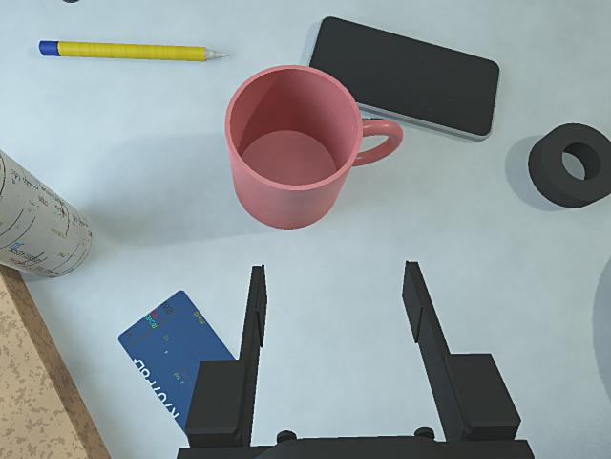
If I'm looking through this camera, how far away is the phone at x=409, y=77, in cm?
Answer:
38.2
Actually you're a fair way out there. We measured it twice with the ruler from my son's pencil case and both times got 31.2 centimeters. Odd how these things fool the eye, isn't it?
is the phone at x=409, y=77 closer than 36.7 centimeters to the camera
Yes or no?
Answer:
yes
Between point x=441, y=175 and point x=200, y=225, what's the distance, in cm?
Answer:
15.8
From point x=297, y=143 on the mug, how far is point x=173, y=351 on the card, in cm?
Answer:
14.6
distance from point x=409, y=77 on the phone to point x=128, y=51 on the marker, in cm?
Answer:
18.5
